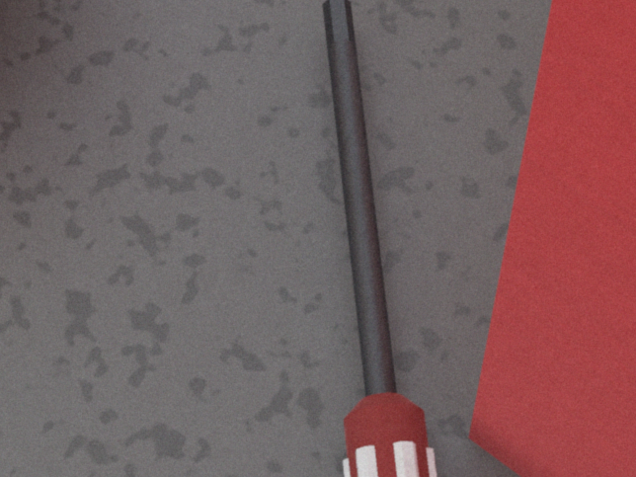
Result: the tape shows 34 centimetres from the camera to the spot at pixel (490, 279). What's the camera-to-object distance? 34 centimetres
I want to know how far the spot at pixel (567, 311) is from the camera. ~25.5 centimetres
